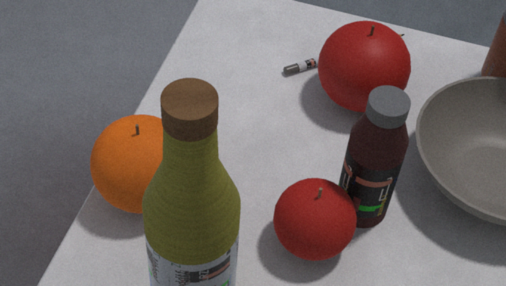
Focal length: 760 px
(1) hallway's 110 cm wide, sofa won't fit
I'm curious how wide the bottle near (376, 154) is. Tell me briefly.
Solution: My estimate is 4.3 cm.
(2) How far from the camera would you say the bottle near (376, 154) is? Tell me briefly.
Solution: It's roughly 55 cm from the lens.
